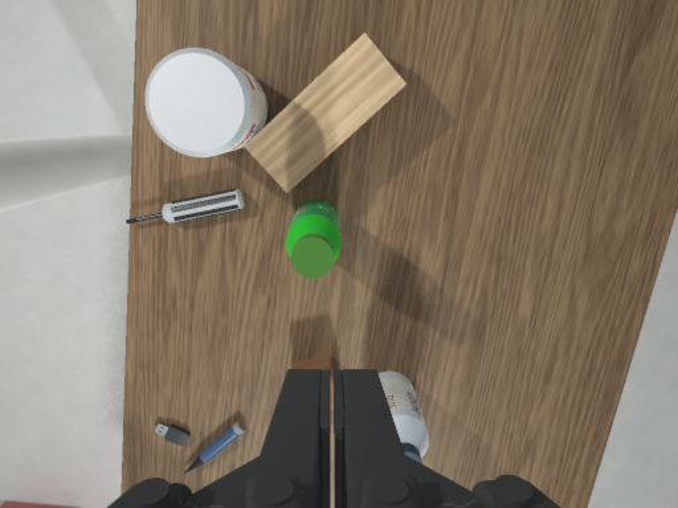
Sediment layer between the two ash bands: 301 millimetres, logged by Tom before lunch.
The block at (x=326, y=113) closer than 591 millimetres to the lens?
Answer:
Yes
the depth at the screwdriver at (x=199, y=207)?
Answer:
About 460 millimetres
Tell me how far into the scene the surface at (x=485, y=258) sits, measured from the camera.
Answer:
About 499 millimetres
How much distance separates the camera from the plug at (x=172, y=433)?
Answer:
About 531 millimetres
